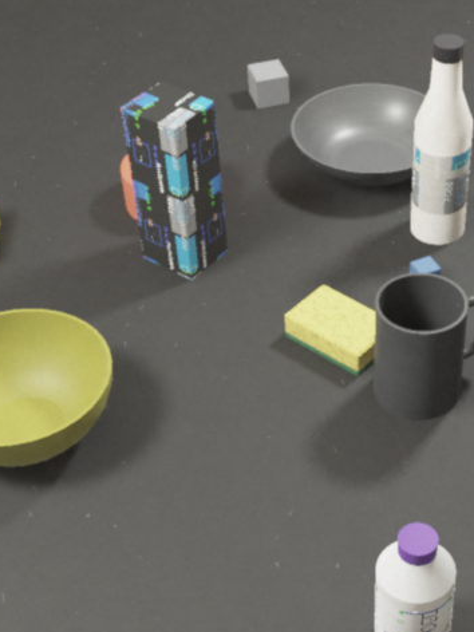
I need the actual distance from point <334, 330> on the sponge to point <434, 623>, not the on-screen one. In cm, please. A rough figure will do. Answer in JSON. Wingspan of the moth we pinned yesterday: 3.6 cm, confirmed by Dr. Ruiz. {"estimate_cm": 37}
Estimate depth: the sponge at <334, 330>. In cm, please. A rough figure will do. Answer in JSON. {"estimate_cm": 120}
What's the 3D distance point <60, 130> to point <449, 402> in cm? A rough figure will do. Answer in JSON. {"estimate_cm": 66}
